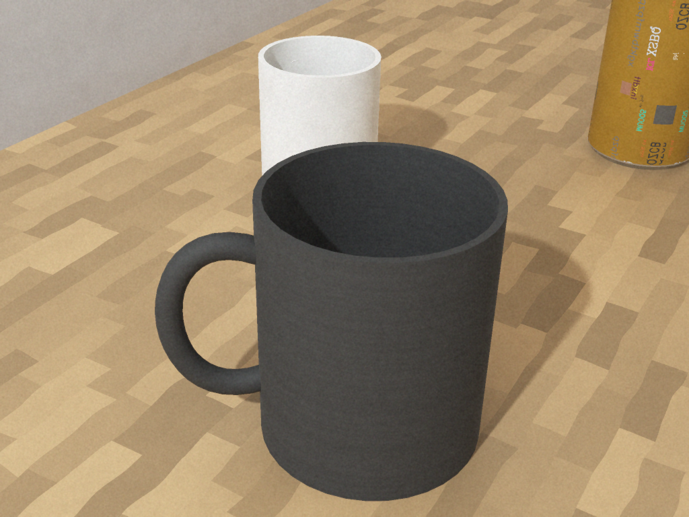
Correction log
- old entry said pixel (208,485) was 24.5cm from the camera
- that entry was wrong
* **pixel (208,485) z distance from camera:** 33.7cm.
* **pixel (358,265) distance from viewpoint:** 27.9cm.
